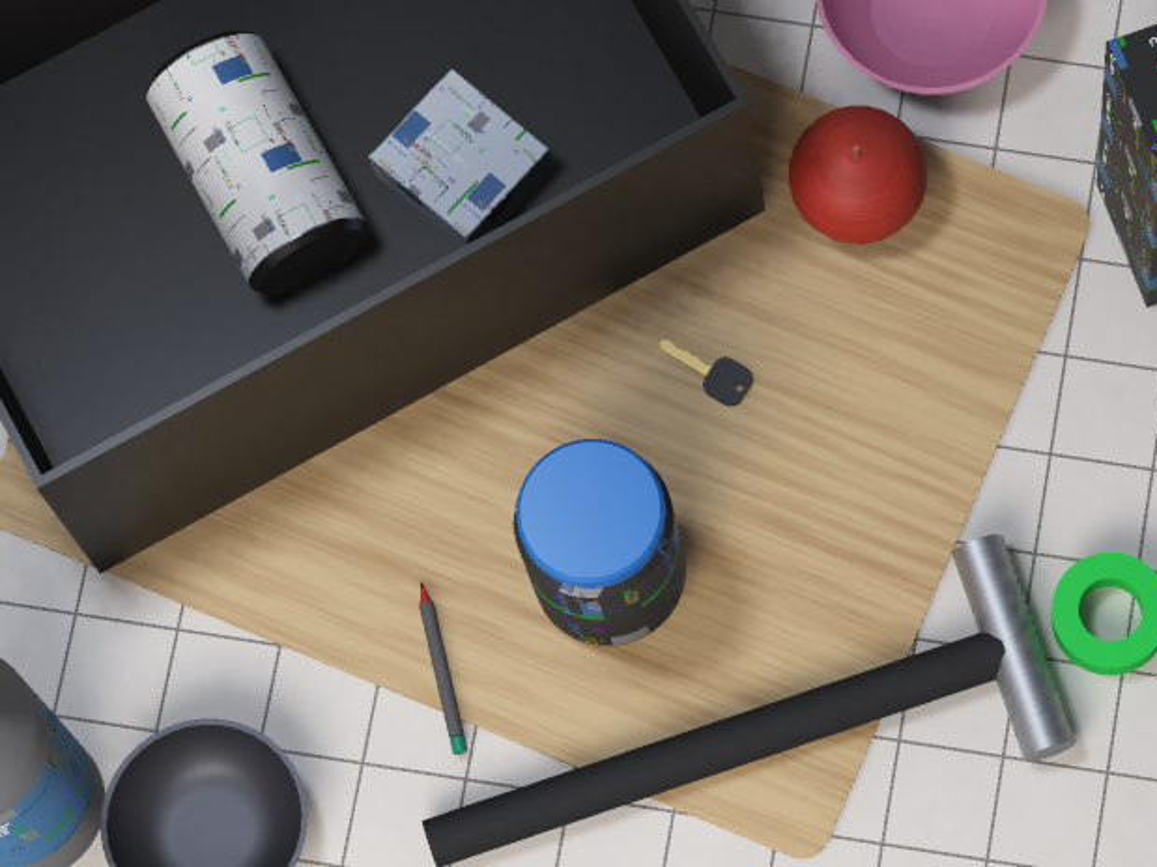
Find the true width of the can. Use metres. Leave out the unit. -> 0.07
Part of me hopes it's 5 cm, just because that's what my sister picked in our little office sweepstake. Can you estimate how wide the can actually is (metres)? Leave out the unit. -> 0.07
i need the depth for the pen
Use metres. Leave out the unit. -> 2.4
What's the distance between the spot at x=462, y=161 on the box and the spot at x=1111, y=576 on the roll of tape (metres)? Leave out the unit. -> 0.39
